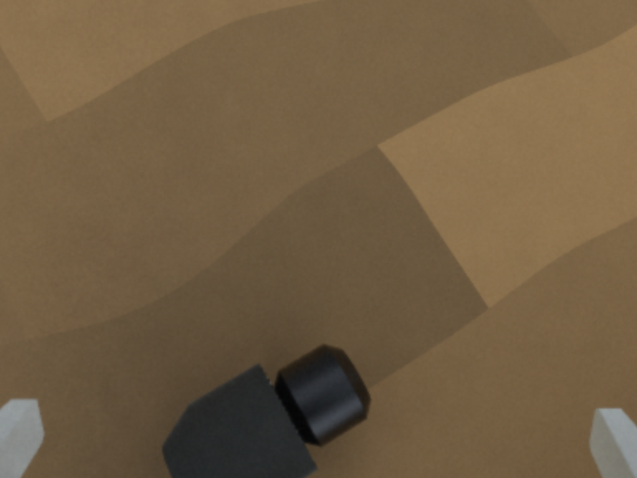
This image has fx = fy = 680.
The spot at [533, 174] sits 14.5 centimetres from the camera.
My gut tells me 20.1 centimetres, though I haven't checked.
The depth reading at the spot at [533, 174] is 14.5 centimetres.
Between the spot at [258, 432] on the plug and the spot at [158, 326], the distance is 3.5 centimetres.
